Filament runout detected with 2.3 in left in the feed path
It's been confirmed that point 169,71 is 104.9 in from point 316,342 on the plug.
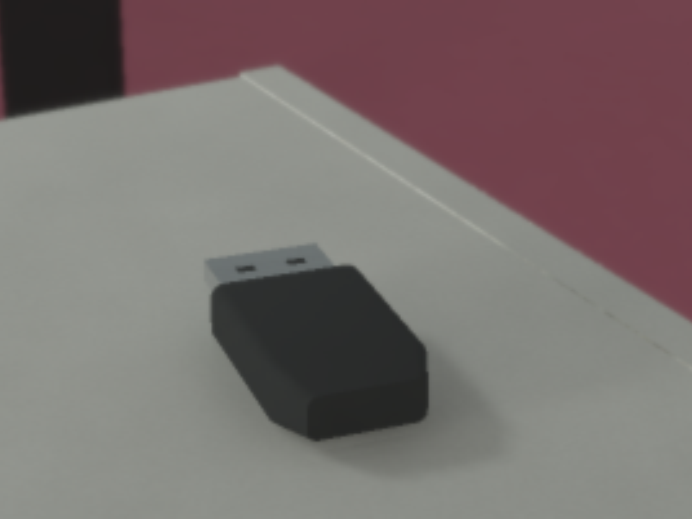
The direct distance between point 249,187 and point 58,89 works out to 66.7 in.
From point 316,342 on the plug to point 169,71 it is 104.9 in.
